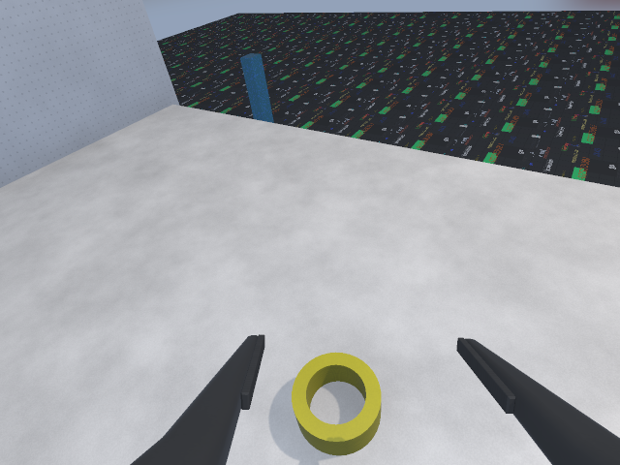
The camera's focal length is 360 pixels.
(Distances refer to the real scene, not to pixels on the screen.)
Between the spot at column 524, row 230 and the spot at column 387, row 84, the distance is 243.6 cm.
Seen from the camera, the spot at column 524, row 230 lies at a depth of 29.4 cm.
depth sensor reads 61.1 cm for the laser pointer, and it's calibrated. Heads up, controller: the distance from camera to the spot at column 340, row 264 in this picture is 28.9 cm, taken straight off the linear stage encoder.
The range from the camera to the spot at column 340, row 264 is 28.9 cm.
